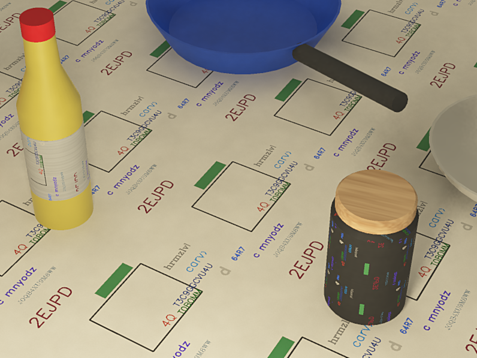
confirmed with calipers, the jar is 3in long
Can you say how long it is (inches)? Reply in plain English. You said it's 3in.
